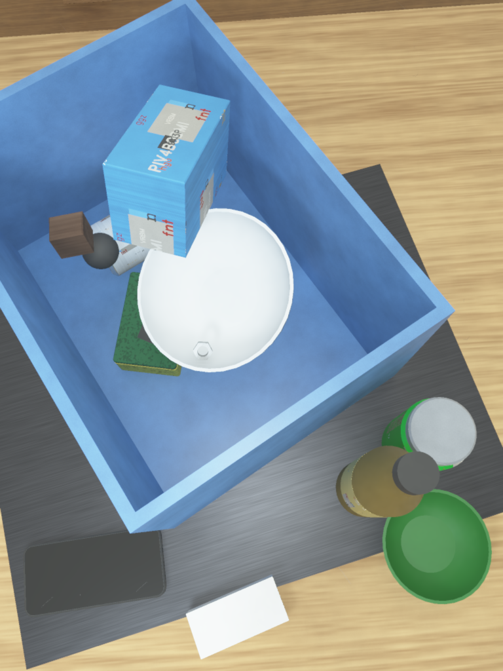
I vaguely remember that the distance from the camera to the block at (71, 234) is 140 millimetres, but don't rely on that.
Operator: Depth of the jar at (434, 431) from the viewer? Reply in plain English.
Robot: The camera is separated from the jar at (434, 431) by 531 millimetres.
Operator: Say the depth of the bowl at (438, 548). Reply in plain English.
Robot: The bowl at (438, 548) has a depth from the camera of 606 millimetres.
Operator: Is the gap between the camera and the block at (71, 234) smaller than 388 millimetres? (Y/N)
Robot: N
